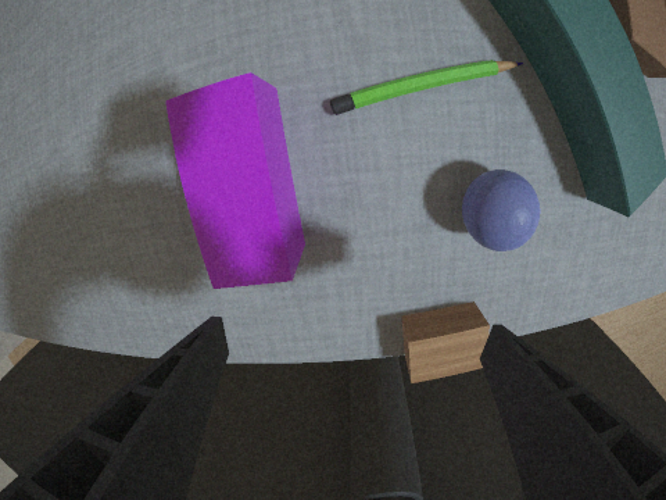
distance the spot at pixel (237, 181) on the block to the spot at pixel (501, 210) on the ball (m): 0.11
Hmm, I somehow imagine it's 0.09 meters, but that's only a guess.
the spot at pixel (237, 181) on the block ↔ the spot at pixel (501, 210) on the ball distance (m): 0.11
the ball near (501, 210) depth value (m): 0.11
